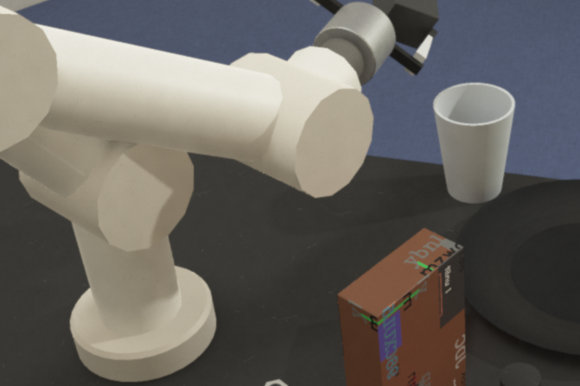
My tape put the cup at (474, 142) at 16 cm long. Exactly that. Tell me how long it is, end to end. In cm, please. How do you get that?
True size: about 16.0 cm (from the question)
Answer: 16.0 cm
